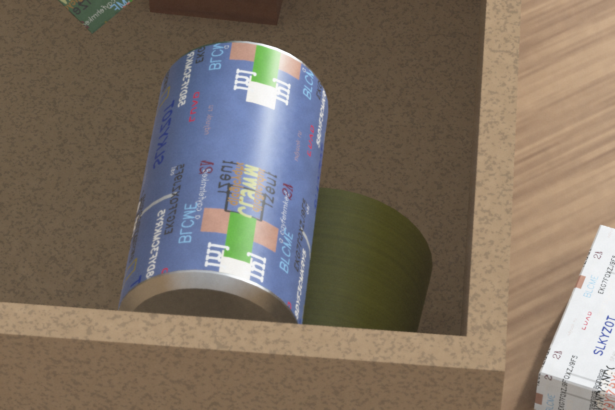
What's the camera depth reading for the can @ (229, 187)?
around 76.9 cm
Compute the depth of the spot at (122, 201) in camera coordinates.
around 96 cm
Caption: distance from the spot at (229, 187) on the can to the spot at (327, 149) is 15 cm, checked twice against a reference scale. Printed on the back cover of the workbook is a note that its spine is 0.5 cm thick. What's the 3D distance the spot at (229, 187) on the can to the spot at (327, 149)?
15 cm
